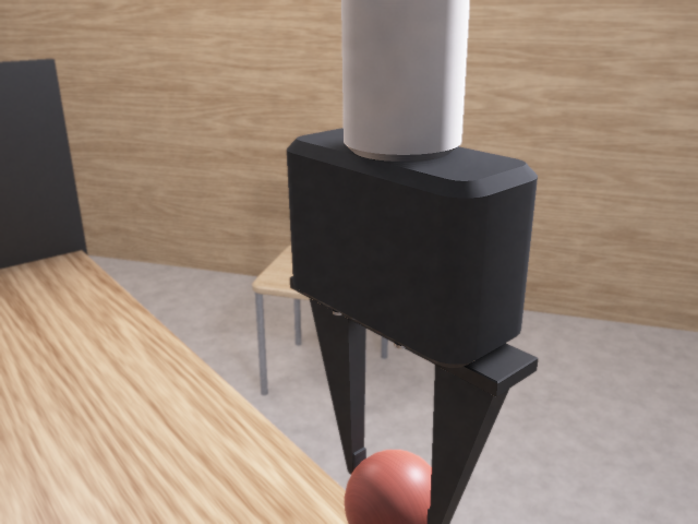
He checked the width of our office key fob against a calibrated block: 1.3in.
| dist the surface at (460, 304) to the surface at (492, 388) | 1.2in |
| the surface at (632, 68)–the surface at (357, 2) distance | 107in |
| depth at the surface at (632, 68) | 101.2in |
